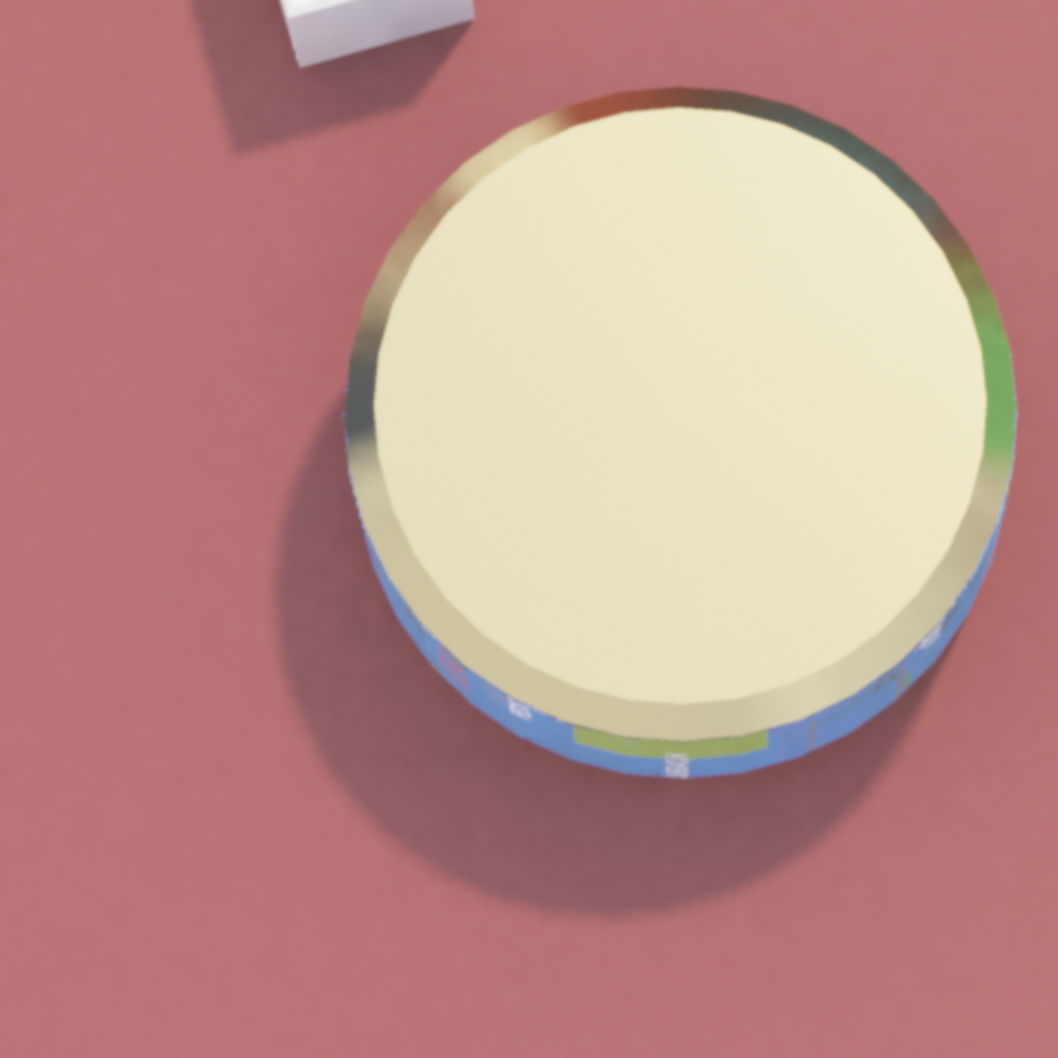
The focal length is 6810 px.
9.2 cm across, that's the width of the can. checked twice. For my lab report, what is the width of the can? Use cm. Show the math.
Physical span: about 9.2 cm (your figure)
Answer: 9.2 cm
